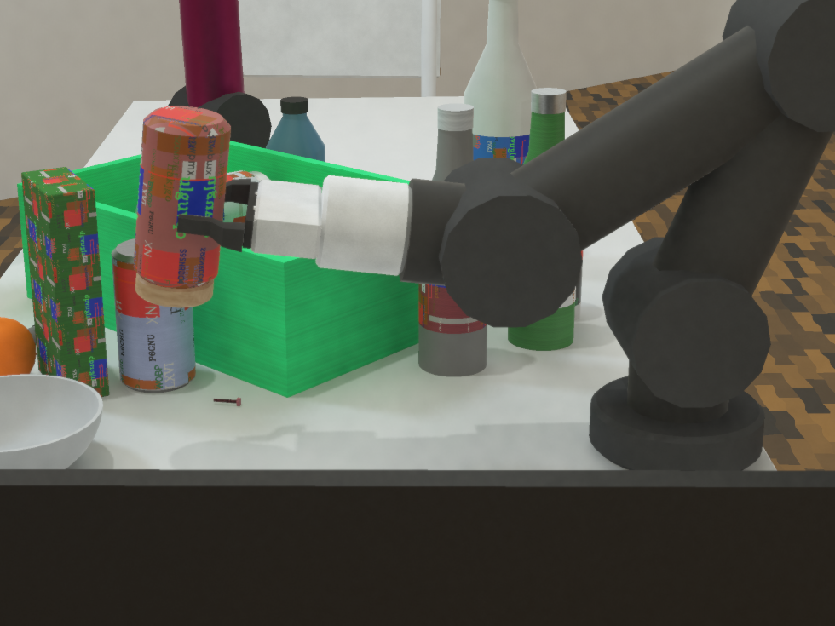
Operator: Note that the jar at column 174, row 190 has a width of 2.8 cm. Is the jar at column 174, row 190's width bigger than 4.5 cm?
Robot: No
